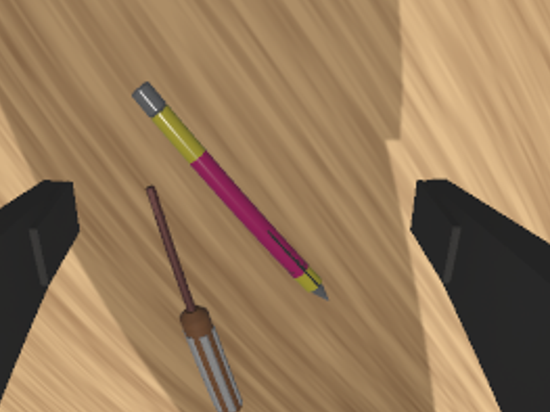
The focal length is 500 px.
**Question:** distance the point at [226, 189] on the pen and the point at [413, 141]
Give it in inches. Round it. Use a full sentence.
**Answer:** From the point at [226, 189] on the pen to the point at [413, 141] it is 3 inches.

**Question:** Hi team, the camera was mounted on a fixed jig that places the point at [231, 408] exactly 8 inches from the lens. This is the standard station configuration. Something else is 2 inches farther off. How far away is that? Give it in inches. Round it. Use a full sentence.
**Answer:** Going by the figure you gave, it's 10 inches.

